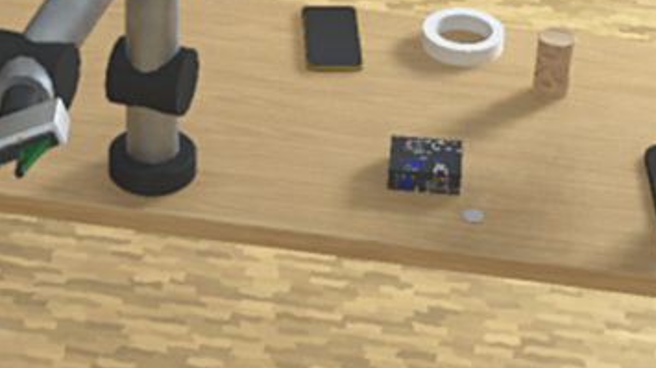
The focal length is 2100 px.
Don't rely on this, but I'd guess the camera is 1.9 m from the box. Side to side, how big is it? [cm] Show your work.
Depth ≈ 245.6 cm
Opposite edges: (390, 162), (460, 168)
Size in the image = √((460 − 390)² + (168 − 162)²) = 70 px
Actual size = depth × size in the image / focal length = 245.6 × 70 / 2100 = 8.2 cm
